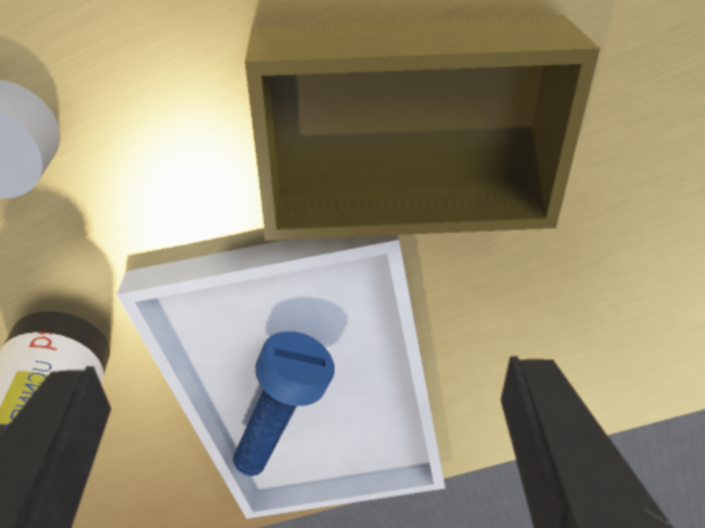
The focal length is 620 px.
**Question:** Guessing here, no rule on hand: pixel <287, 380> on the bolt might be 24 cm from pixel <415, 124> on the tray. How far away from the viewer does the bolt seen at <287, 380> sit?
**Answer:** 28.7 cm

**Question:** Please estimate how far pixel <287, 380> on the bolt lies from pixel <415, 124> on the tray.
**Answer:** 12.9 cm

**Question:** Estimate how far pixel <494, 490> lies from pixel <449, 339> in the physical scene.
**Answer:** 162.2 cm

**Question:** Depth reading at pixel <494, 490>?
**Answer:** 179.3 cm

